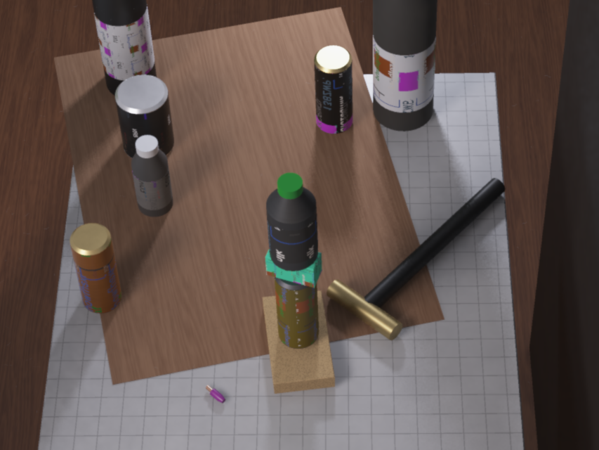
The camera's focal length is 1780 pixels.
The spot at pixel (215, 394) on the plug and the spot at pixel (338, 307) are 0.2 metres apart.
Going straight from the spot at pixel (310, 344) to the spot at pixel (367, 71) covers 1.4 metres.
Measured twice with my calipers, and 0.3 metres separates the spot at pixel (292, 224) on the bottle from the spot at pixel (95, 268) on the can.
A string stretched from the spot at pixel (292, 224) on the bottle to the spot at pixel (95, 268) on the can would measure 0.3 metres.
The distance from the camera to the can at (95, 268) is 2.1 metres.
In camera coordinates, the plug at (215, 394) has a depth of 2.1 metres.
